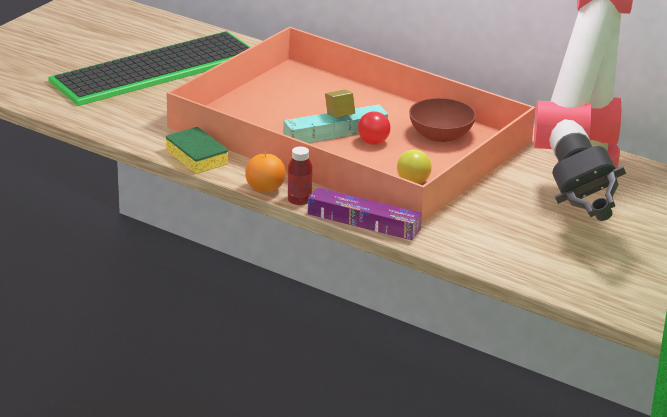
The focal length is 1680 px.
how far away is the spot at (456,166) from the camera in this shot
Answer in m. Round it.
3.1m.
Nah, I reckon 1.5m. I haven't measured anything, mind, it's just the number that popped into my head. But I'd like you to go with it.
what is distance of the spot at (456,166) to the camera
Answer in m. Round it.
3.1m.
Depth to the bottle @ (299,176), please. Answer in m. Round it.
3m.
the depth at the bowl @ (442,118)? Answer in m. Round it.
3.4m.
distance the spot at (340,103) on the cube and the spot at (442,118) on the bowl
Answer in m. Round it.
0.2m.
